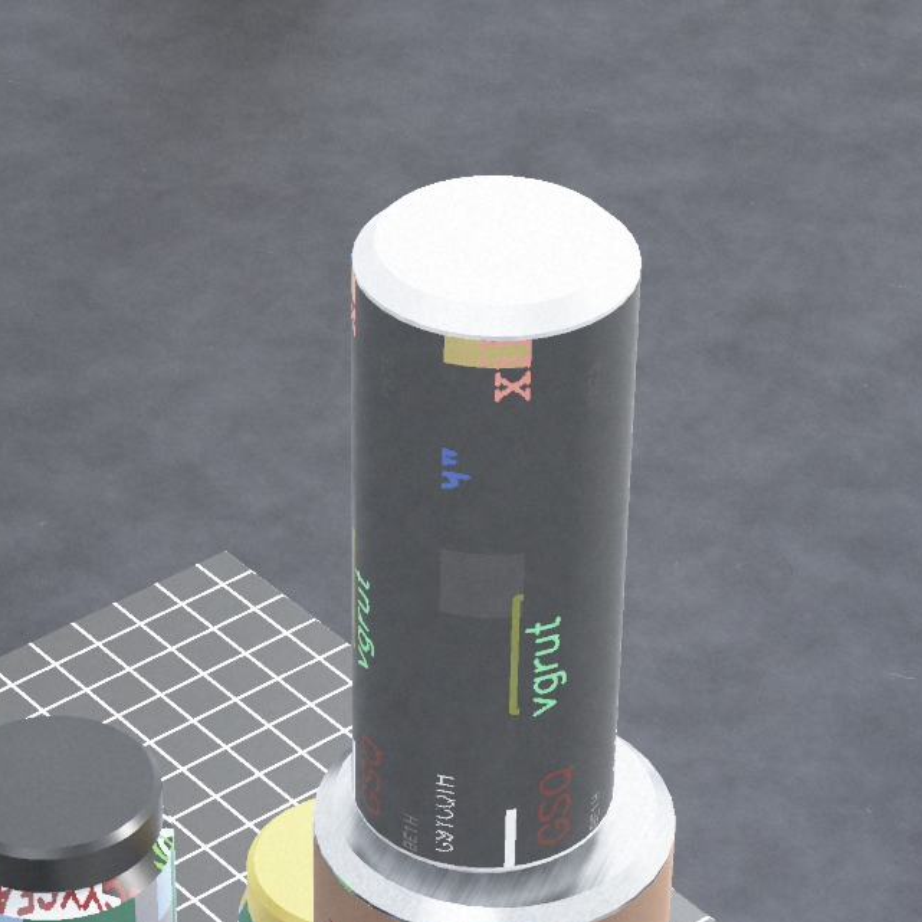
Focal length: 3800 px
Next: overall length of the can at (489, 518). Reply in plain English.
Probably 139 mm.
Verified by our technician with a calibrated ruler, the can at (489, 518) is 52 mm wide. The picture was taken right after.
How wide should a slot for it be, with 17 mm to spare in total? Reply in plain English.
That would be 69 mm.
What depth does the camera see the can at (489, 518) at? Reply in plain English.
It's 700 mm away.
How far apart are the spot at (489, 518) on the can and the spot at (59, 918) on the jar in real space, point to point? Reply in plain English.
I get 297 mm.
